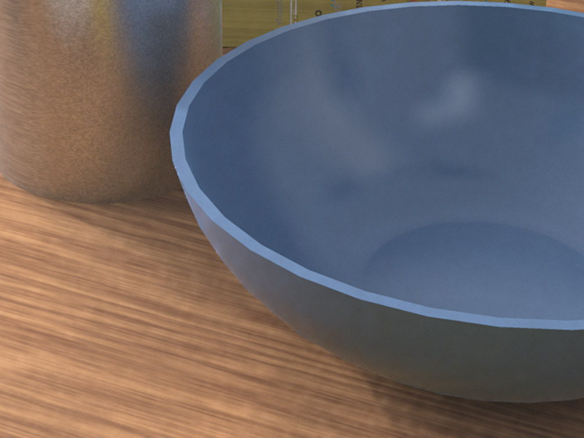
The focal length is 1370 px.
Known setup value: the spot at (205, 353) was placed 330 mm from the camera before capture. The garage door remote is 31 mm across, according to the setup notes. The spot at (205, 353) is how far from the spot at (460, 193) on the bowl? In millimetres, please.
96
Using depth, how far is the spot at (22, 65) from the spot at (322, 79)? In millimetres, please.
82
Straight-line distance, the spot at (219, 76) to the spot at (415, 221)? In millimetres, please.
68
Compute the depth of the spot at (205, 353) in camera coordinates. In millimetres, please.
330
